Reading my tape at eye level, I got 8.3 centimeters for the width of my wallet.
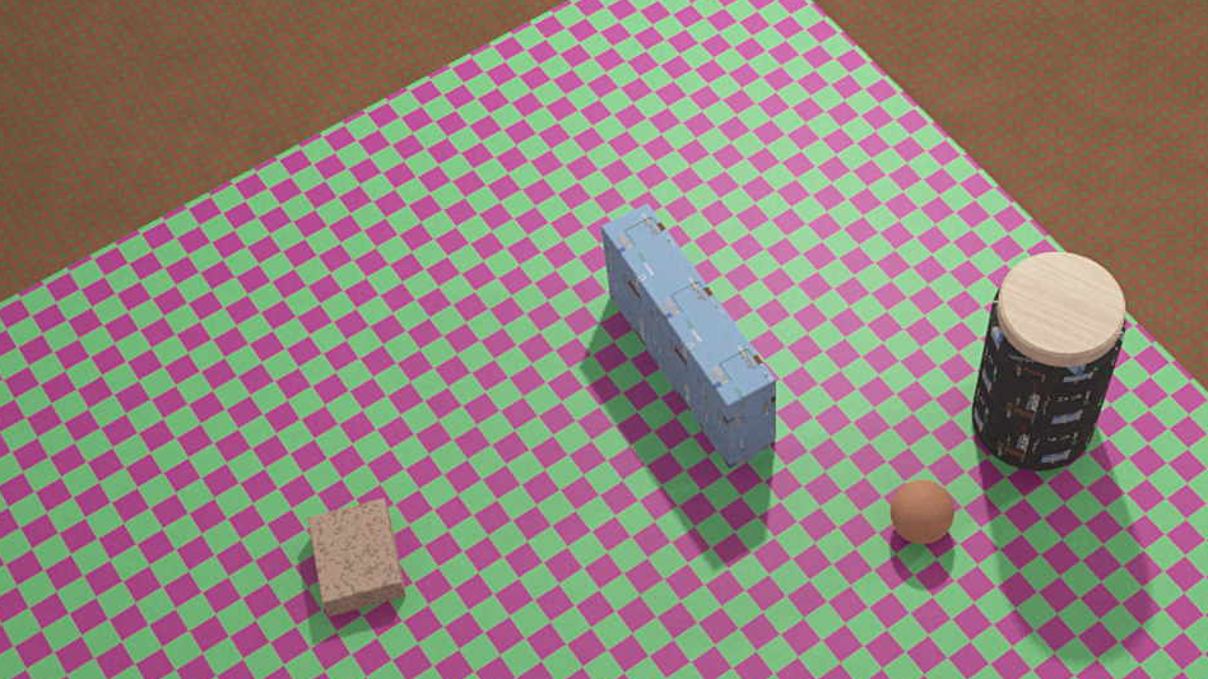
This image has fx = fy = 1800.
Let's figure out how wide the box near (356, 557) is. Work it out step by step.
Distance from the camera: about 118.4 cm
Endpoints: (316, 565), (396, 549)
Apparent size = sqrt((396 - 316)^2 + (565 - 549)^2) = 82 px
Actual size = distance from the camera * apparent size / focal length = 118.4 * 82 / 1800 = 5.4 cm
